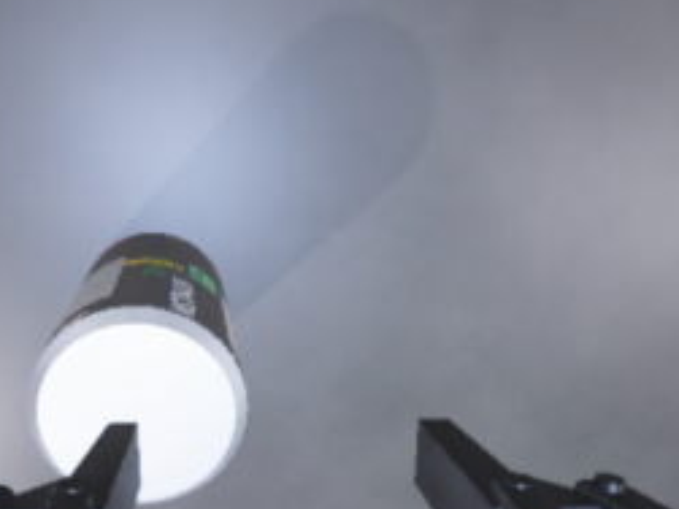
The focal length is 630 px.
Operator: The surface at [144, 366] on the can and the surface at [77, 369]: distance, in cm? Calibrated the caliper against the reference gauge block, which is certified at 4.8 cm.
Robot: 1.9 cm
